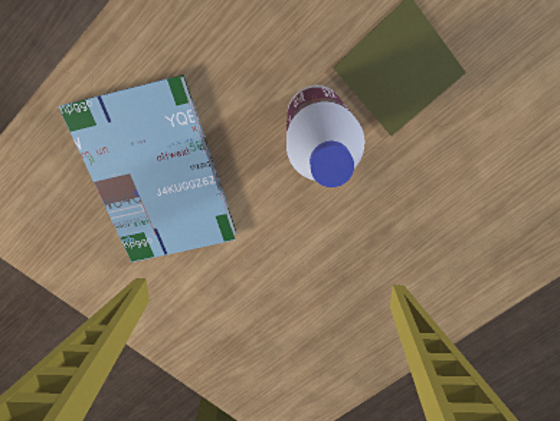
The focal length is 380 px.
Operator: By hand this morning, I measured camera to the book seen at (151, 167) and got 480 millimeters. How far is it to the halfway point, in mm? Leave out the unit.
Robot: 240
